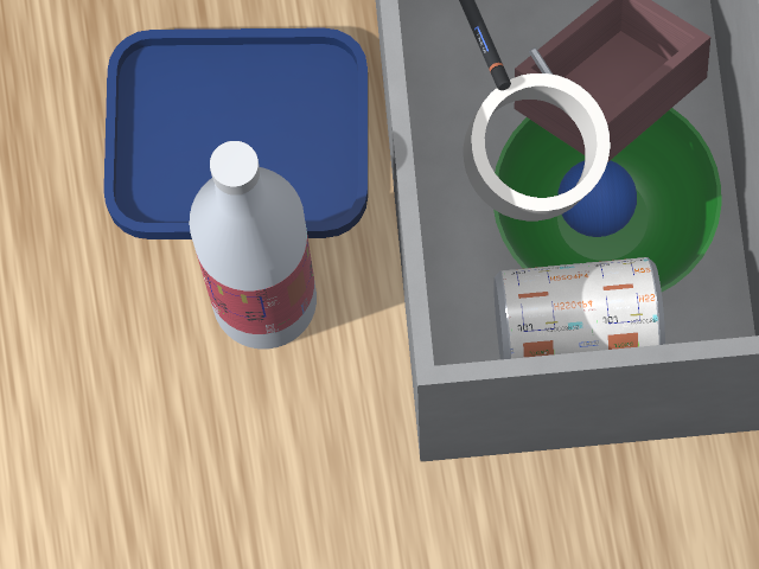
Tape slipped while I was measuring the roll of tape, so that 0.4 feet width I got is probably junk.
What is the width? ~0.3 feet
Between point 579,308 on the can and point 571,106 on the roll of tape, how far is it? ~0.5 feet
